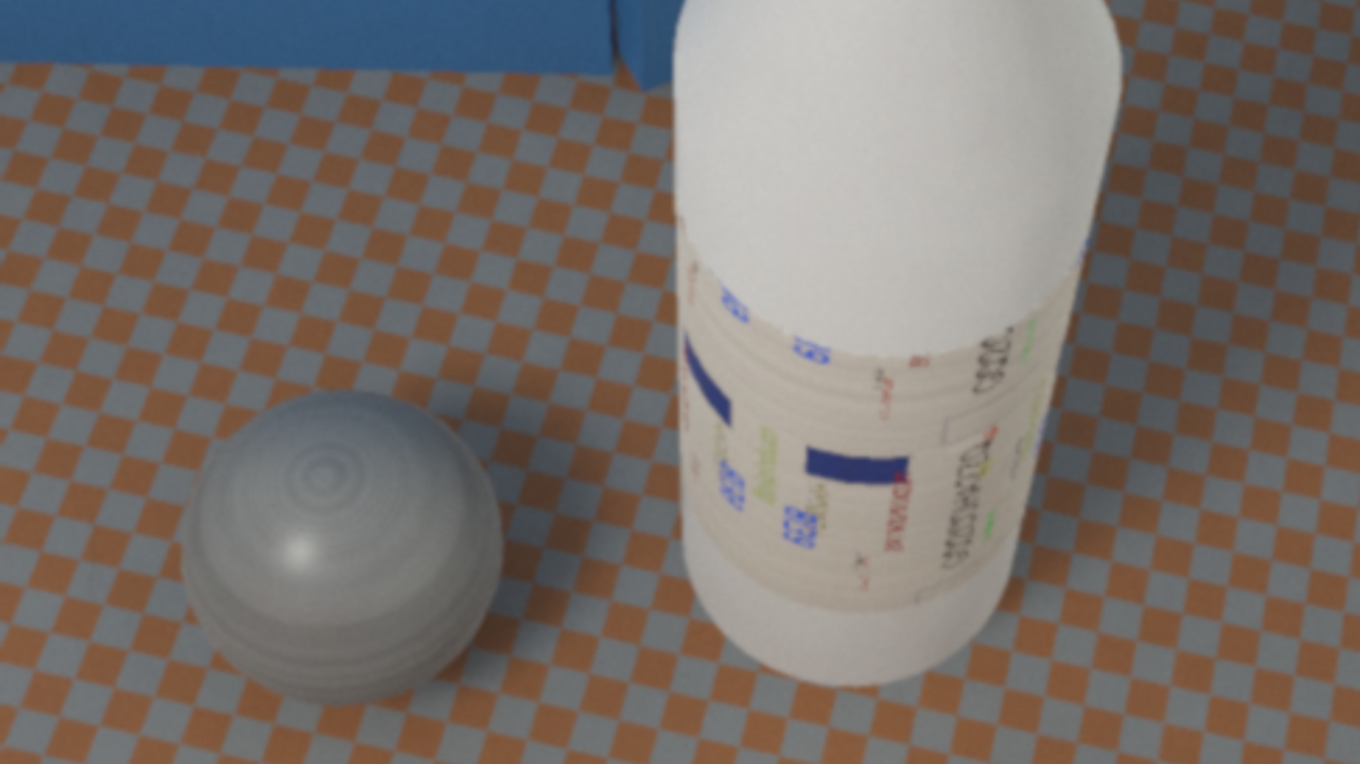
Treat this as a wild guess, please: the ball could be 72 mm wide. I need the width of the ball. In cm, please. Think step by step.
Depth ≈ 55.4 cm
Edge pixels: (183, 547), (502, 547)
Apparent span = 502 - 183 = 319 px
Focal length ≈ 2680 px
Actual span = depth · apparent span / focal length = 55.4 · 319 / 2680 = 6.6 cm
